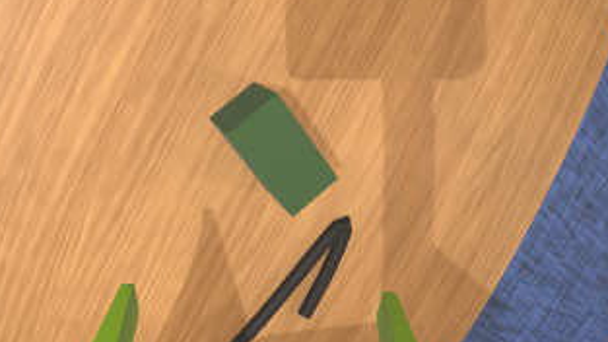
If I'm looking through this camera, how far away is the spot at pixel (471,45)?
0.24 m
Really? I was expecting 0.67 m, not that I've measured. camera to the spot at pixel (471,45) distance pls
0.24 m
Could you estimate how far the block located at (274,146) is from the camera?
0.19 m
